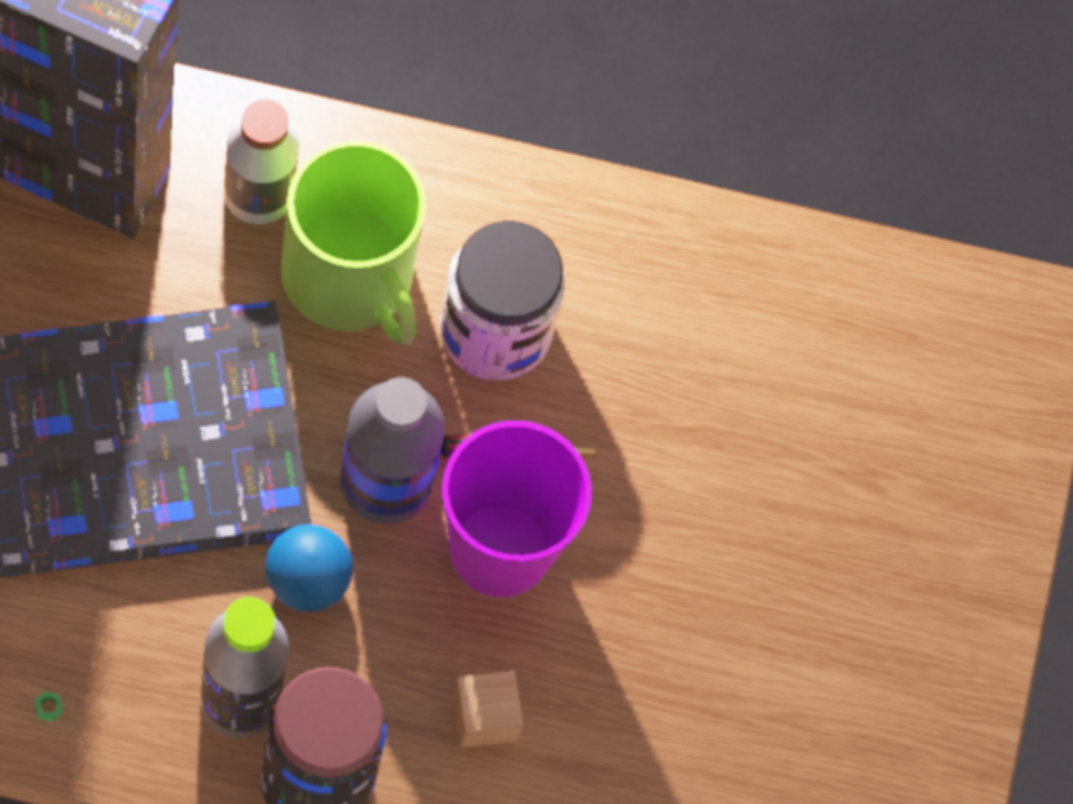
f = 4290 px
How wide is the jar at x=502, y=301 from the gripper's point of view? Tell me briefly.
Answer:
roughly 0.07 m
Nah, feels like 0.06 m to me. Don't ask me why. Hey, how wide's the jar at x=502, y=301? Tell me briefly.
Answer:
0.07 m, roughly.
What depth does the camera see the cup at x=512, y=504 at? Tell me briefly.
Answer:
2.7 m or so.
